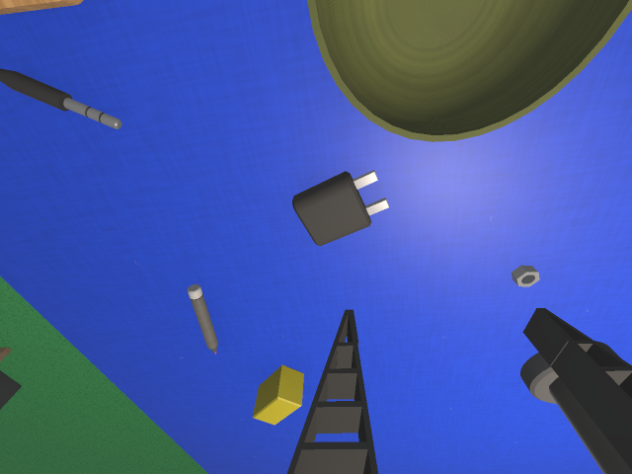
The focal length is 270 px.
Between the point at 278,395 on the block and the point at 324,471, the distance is 221mm.
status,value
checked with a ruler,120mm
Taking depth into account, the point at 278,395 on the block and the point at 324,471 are 120mm apart.
